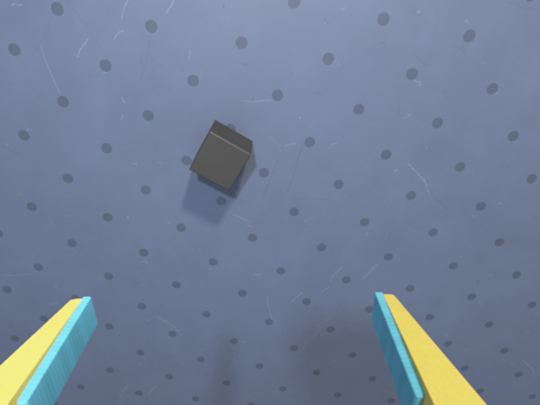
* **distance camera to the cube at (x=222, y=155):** 0.322 meters.
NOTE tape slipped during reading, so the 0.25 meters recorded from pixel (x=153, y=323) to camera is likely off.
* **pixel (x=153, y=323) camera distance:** 0.453 meters.
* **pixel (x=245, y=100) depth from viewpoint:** 0.34 meters.
